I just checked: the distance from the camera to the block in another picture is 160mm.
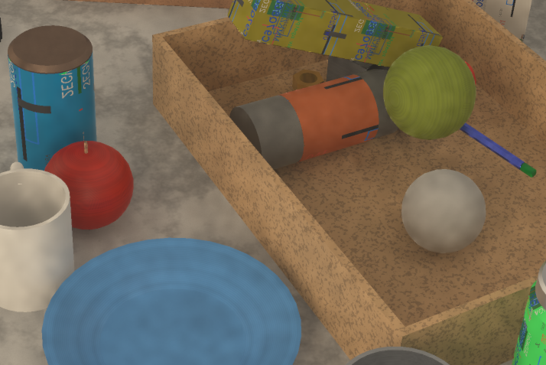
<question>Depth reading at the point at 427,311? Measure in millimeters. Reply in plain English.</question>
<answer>The z-distance from the camera to the point at 427,311 is 925mm.</answer>
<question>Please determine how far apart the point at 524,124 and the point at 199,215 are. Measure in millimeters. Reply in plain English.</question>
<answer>From the point at 524,124 to the point at 199,215 it is 323mm.</answer>
